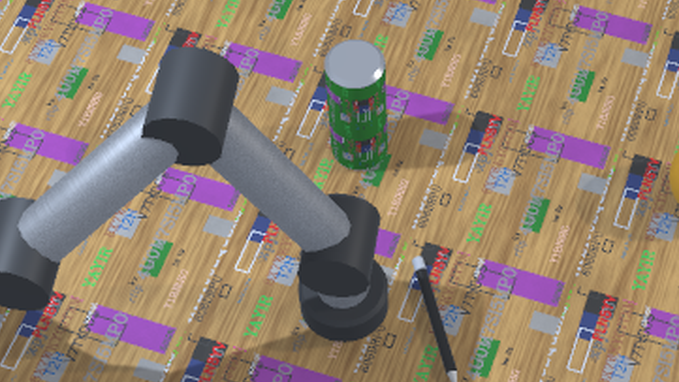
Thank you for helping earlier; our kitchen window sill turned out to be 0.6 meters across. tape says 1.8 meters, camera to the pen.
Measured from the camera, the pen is 1.8 meters away.
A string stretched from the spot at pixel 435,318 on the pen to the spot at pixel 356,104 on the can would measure 0.27 meters.
